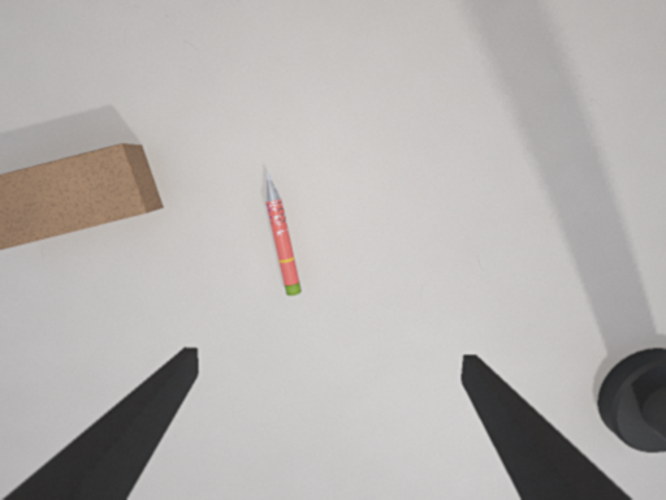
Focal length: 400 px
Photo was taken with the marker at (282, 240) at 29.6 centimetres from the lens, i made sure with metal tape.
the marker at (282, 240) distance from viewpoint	29.6 centimetres
